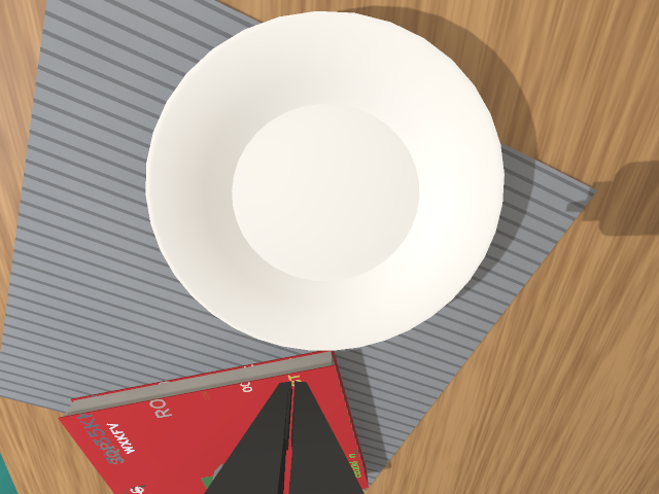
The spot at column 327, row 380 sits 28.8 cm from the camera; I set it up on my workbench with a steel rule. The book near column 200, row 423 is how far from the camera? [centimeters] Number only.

30.3

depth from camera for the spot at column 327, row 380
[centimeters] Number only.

28.8

